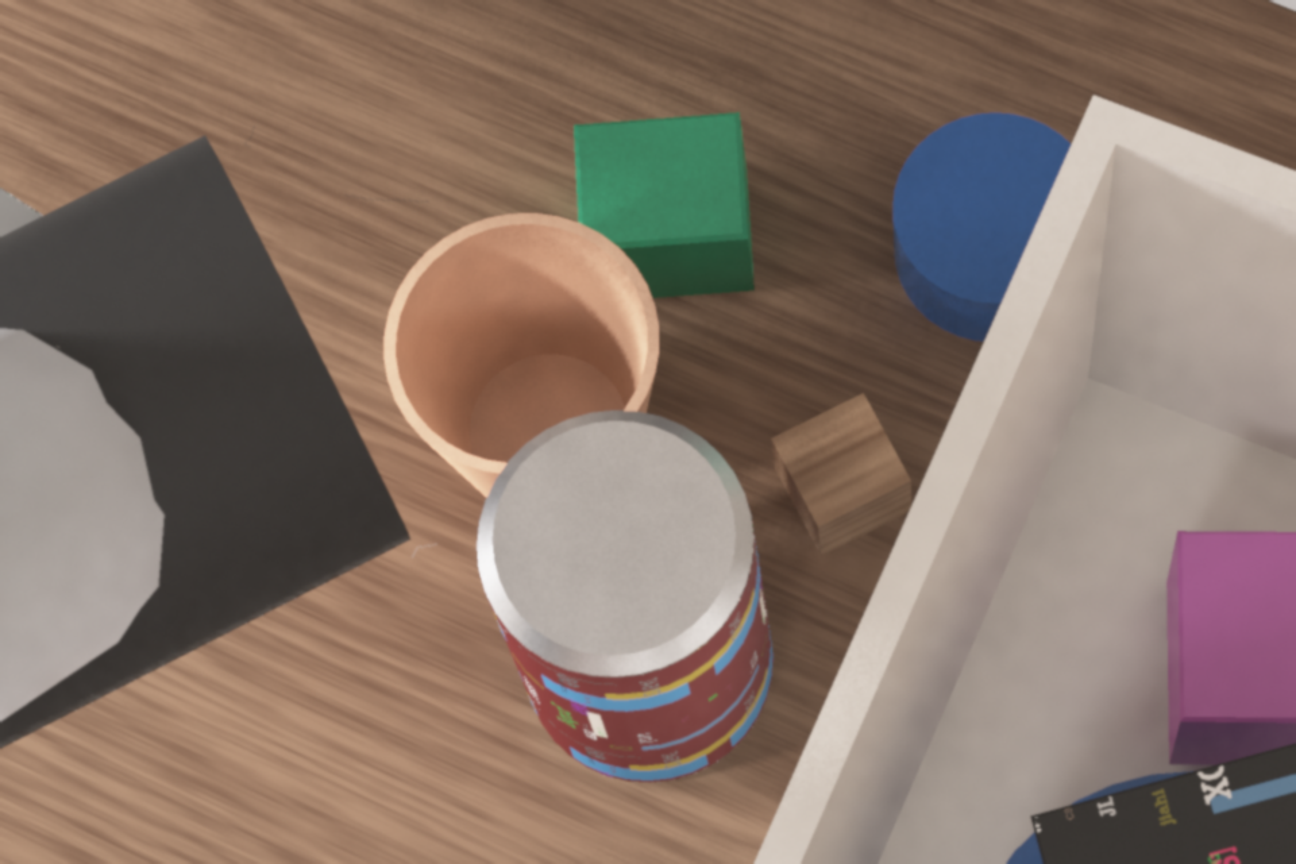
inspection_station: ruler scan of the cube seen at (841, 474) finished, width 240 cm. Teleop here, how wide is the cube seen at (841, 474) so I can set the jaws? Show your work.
240 cm can't be right, so I'll go by the picture.
Depth: about 100.5 cm
Endpoints: (792, 499), (893, 448)
Size in the image = sqrt((893 - 792)^2 + (499 - 448)^2) = 113 px
Focal length: about 3810 px
Real size = depth * size in the image / focal length = 100.5 * 113 / 3810 = 3.0 cm
